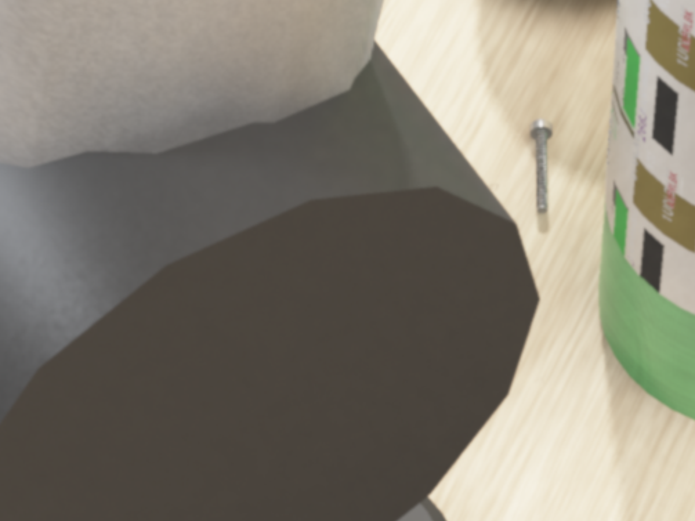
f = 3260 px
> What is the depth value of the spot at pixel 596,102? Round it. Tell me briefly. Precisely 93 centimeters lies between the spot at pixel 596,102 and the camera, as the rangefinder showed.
The camera is 93 centimeters from the spot at pixel 596,102.
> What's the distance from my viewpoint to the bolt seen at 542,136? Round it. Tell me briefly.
92 centimeters from the camera.
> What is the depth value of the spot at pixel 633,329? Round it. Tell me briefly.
Depth: 85 centimeters.
